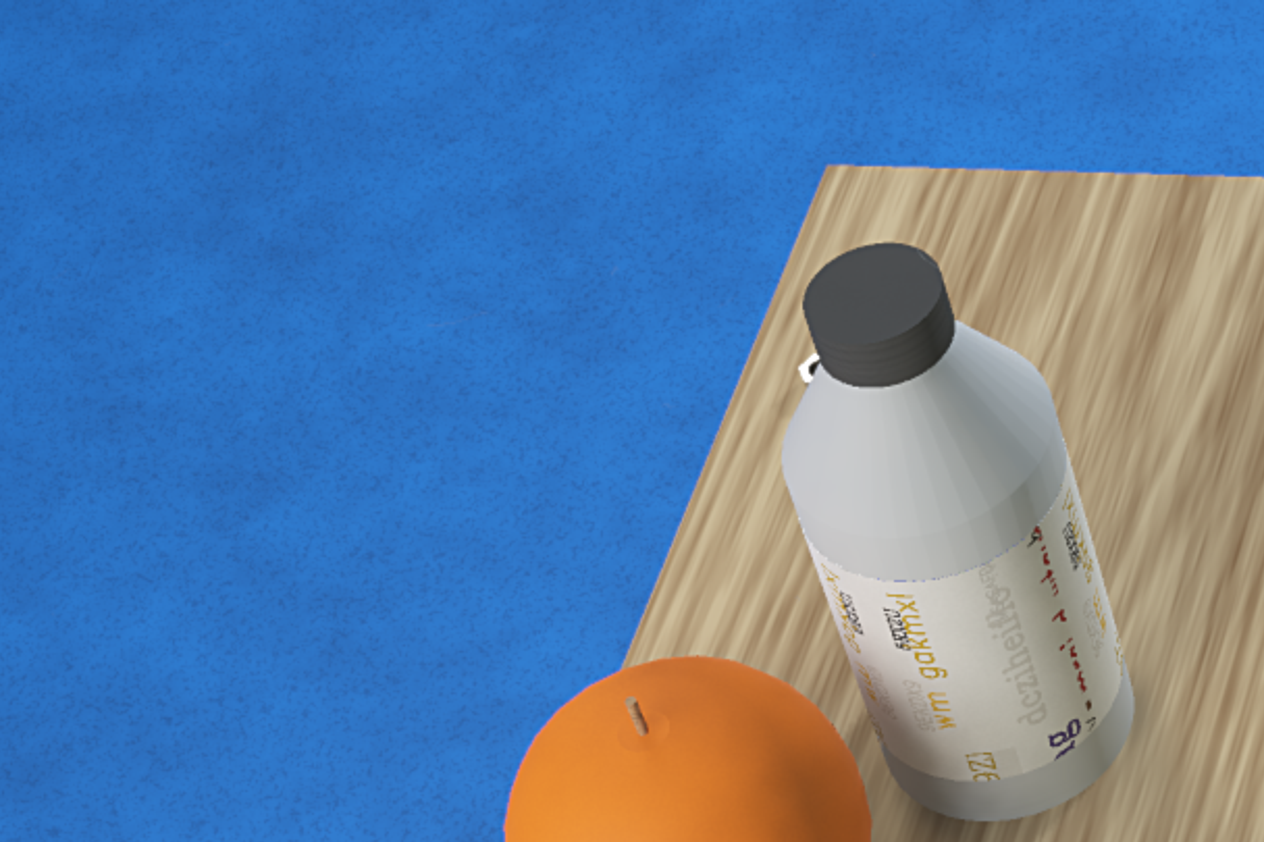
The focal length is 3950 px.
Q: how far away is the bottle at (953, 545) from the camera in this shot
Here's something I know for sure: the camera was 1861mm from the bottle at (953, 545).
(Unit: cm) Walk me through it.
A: Distance = 186.1 cm (your figure)
There's nothing to calculate: the depth is 186.1 cm.
